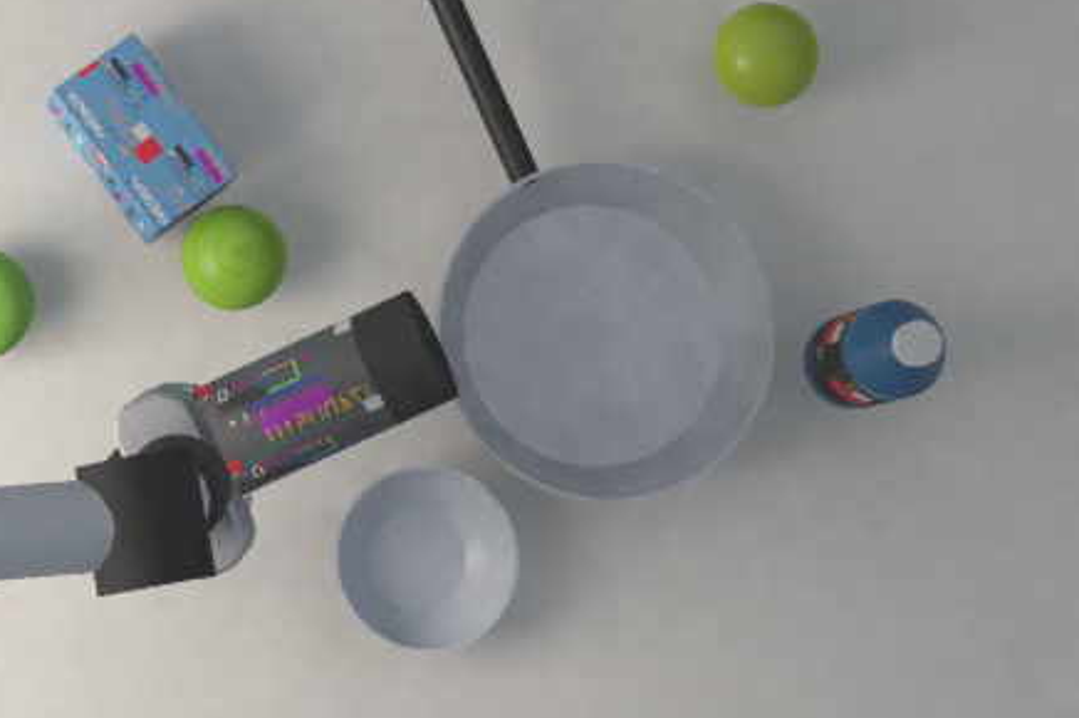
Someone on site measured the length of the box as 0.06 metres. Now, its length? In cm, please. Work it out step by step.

True size = 6.0 cm (given)
So the length is 6.0 cm.
